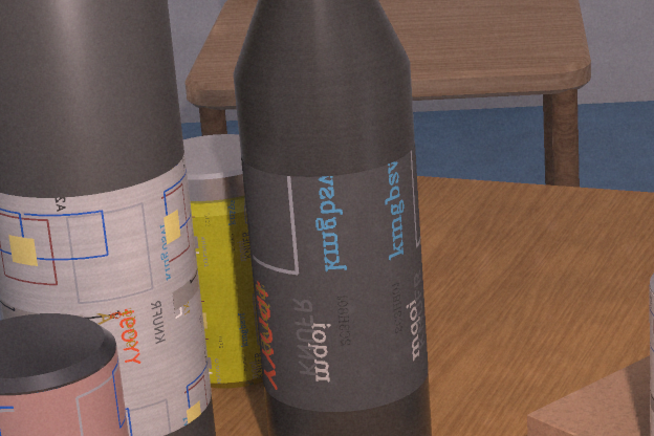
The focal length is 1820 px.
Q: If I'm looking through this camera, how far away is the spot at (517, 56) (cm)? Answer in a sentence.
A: Its depth is about 196.6 centimetres.
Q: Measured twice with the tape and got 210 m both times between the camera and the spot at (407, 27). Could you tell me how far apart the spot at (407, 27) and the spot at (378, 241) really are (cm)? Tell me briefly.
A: Around 135.5 centimetres.
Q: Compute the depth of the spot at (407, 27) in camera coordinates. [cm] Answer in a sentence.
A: 210 m can't be right. It looks like about 210.9 centimetres.
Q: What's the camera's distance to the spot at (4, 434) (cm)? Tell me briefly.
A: Looks like 66.1 centimetres.
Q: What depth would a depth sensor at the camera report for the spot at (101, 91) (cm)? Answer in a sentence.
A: The spot at (101, 91) sits about 72.5 centimetres away.
